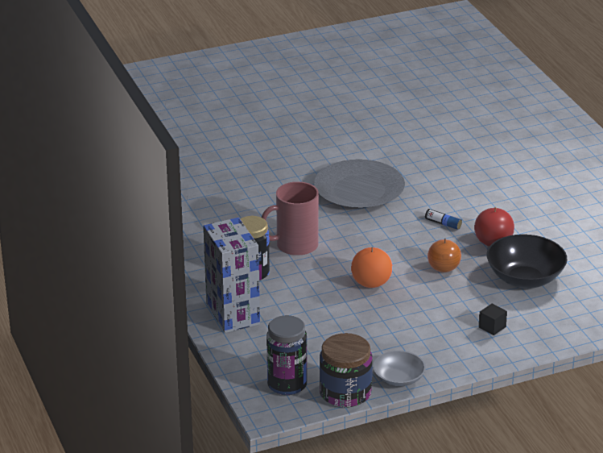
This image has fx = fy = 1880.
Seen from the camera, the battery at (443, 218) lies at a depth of 356 centimeters.
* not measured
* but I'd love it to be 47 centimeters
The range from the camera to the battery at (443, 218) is 356 centimeters.
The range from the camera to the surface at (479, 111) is 393 centimeters.
